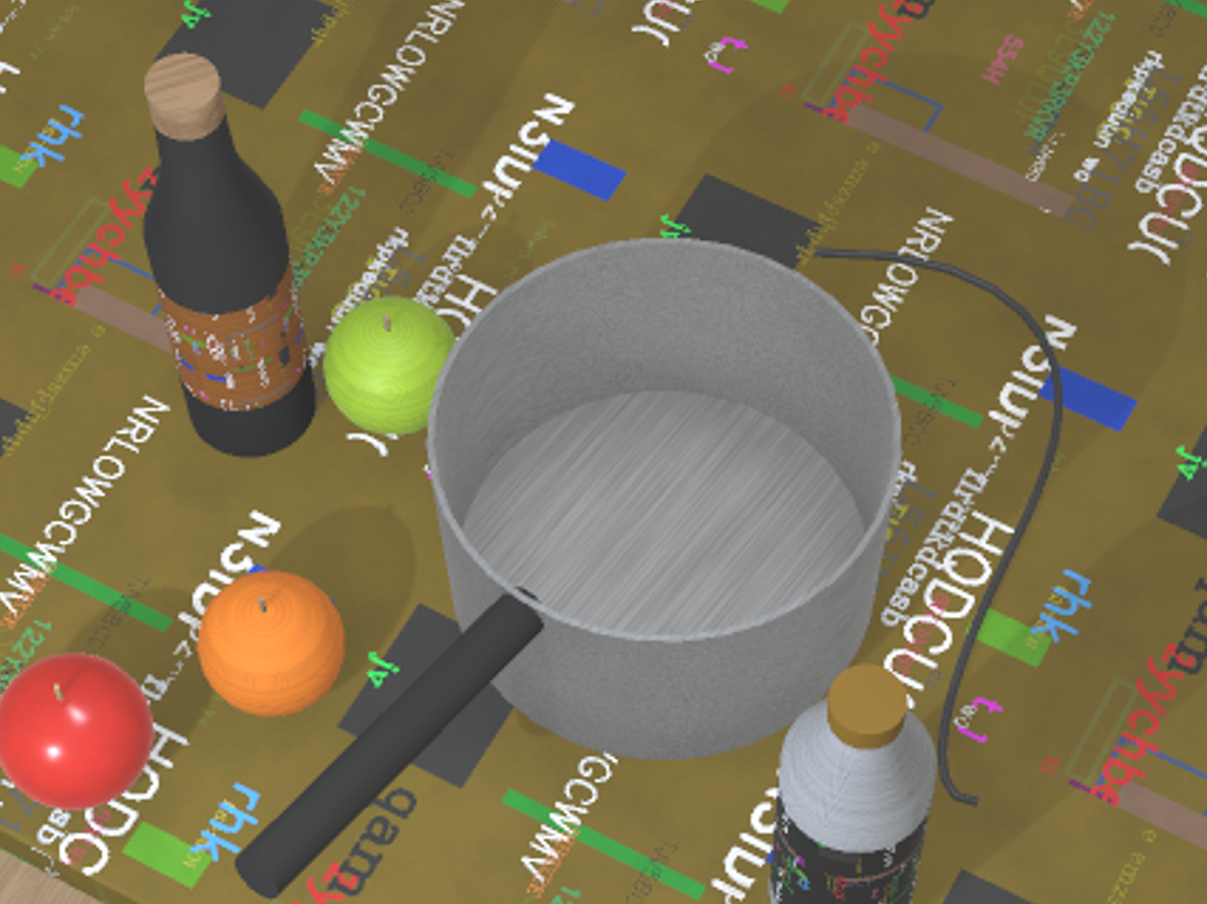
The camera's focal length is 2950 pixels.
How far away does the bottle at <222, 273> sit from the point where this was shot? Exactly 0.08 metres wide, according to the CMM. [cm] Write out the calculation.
Actual span ≈ 8.0 cm (from the question)
Endpoints: (152, 268), (286, 241)
Apparent span = sqrt((286 - 152)^2 + (268 - 241)^2) = 137 px
Distance = focal length * actual span / apparent span = 2950 * 8.0 / 137 = 172.3 cm
